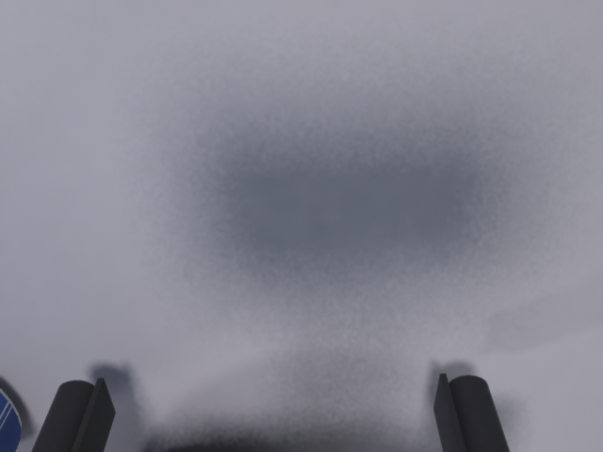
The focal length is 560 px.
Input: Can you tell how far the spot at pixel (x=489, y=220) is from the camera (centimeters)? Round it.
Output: 13
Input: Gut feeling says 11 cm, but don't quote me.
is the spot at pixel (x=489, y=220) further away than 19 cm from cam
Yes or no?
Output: no
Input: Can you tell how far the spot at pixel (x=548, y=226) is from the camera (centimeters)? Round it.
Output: 13
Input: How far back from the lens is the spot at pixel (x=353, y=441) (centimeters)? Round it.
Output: 18
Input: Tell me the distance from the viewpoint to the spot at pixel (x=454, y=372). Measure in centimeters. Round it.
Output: 16
